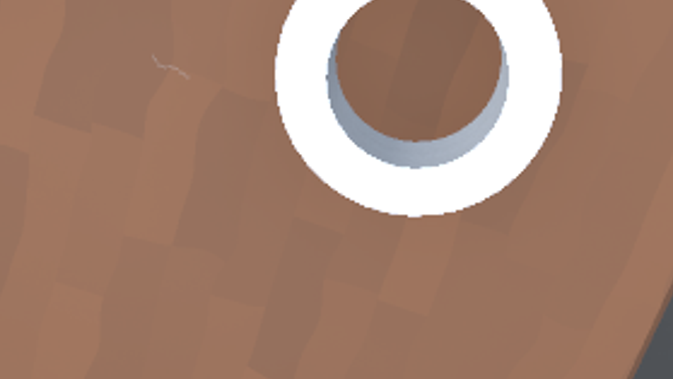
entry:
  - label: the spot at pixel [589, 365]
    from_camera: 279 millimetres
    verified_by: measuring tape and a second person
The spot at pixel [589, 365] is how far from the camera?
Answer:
I'll go with the given 279 millimetres.
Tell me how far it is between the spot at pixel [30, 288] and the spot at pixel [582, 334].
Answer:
It comes to 161 millimetres.
